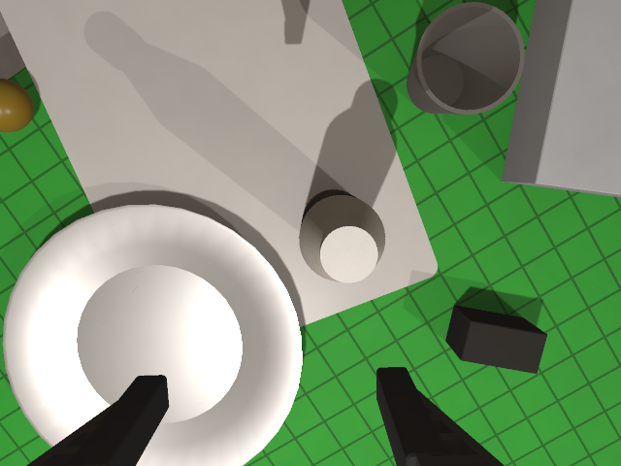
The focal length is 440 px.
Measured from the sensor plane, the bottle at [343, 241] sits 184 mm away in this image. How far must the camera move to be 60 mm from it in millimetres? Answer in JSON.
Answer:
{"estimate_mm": 124}
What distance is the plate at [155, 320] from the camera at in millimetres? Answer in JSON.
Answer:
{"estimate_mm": 326}
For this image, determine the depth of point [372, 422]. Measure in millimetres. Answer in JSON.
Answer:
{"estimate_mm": 341}
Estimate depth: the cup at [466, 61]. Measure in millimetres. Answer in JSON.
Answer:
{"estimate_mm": 291}
